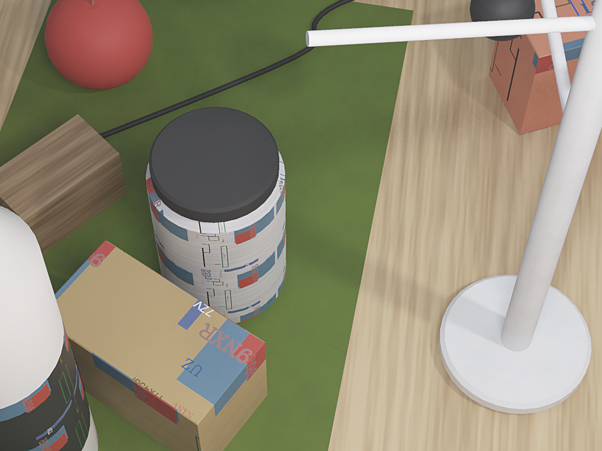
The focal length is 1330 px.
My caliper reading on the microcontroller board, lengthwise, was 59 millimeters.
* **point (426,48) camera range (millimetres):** 1066
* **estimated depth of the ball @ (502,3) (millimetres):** 793
